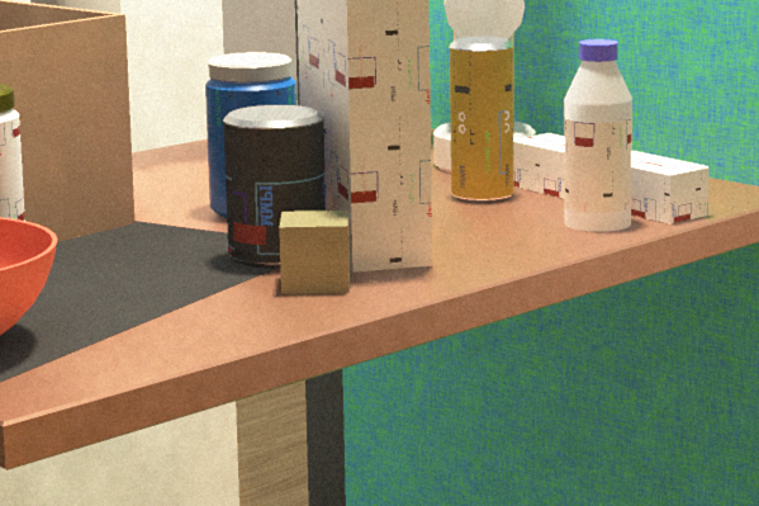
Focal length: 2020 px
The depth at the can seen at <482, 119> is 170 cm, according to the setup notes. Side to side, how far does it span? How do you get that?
Distance = 170.0 cm (as stated)
Endpoints: (450, 120), (512, 120)
Size in the image = 512 - 450 = 62 px
Actual size = distance * size in the image / focal length = 170.0 * 62 / 2020 = 5.2 cm
